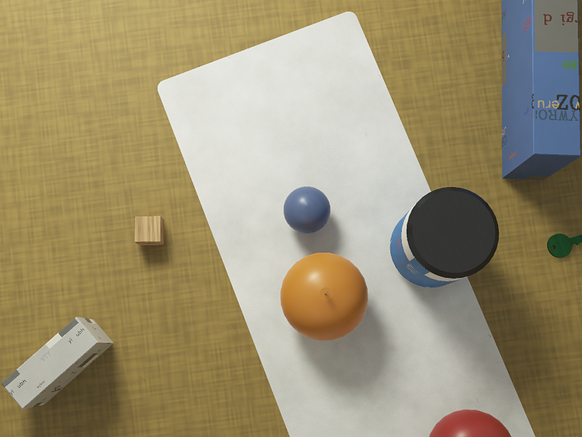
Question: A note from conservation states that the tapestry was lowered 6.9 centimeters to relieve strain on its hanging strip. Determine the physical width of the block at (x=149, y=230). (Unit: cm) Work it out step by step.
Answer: Depth: about 76.8 cm
Endpoints: (135, 230), (163, 230)
Size in the image = 163 - 135 = 28 px
Focal length: about 850 px
Actual size = depth * size in the image / focal length = 76.8 * 28 / 850 = 2.5 cm
